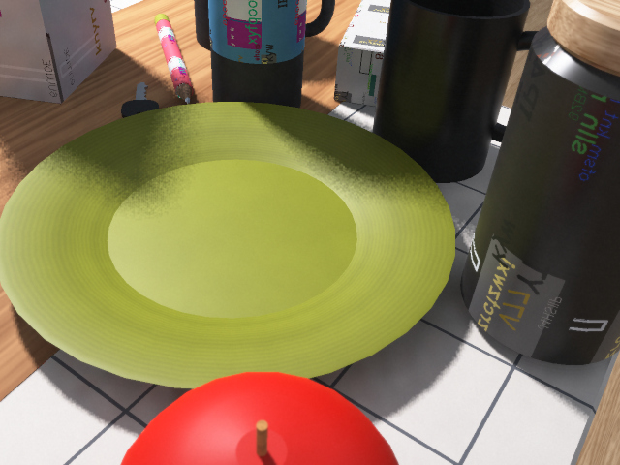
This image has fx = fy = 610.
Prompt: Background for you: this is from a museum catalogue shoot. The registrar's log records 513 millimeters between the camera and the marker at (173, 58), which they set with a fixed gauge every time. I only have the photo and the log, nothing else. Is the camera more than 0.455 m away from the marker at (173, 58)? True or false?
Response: true

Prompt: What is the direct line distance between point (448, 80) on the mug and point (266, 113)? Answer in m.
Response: 0.135 m

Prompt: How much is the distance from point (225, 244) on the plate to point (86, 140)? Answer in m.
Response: 0.127 m

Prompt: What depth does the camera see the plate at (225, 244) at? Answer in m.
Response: 0.349 m

